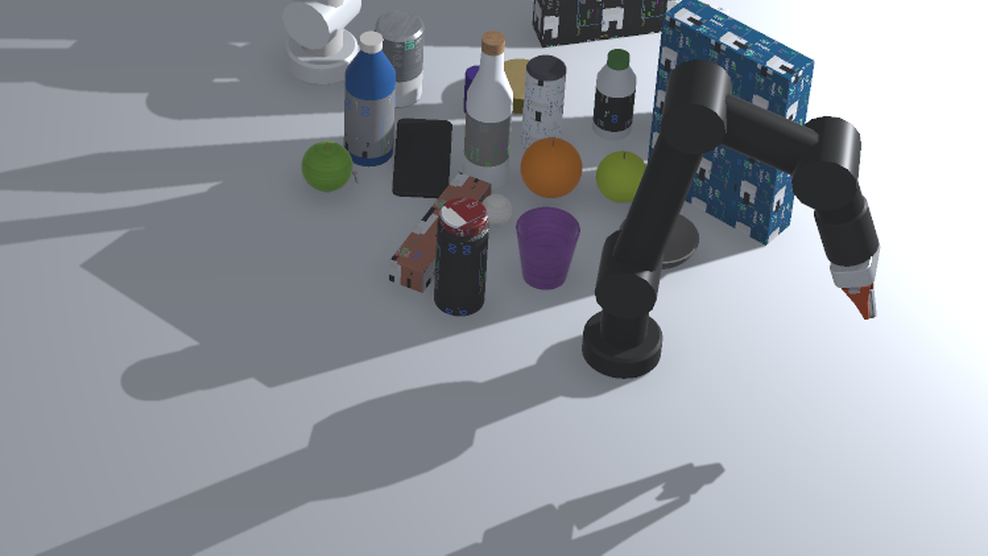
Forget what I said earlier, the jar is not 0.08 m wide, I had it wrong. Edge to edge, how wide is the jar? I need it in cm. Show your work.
Distance ≈ 376.0 cm
Opposite edges: (435, 256), (485, 258)
Apparent size = √((485 - 435)² + (258 - 256)²) = 50 px
Focal length ≈ 3040 px
True size = distance × apparent size / focal length = 376.0 × 50 / 3040 = 6.2 cm
